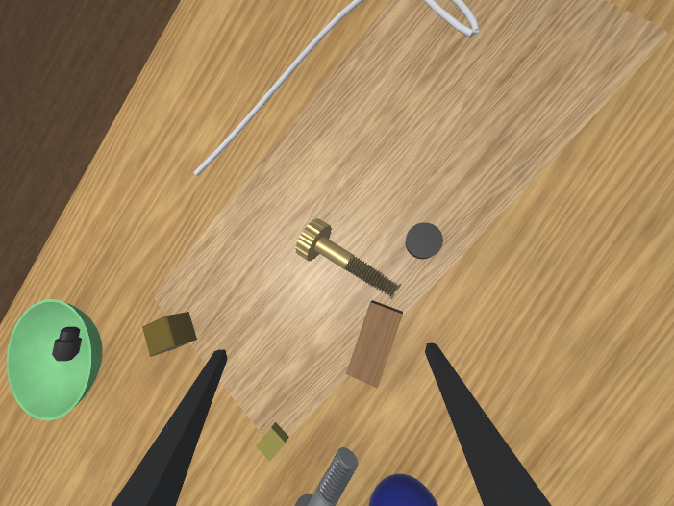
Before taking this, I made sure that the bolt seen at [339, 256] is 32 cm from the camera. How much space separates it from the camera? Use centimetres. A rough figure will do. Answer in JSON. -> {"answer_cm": 32}
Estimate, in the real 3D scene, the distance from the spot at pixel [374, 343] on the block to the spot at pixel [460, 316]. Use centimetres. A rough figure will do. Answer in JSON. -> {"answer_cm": 11}
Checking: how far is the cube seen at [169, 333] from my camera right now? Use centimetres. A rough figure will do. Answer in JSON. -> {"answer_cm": 36}
